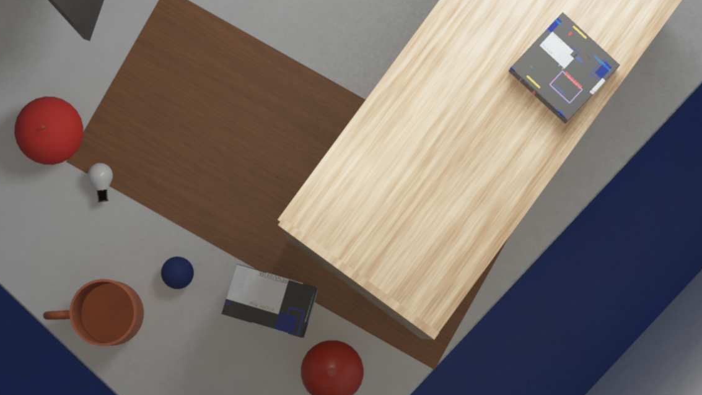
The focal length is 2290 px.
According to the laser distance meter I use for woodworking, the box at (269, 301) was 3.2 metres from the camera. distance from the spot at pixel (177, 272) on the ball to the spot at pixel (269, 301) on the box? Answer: Around 0.21 metres
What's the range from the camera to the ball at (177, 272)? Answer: Around 3.35 metres
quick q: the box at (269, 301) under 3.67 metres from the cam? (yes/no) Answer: Yes
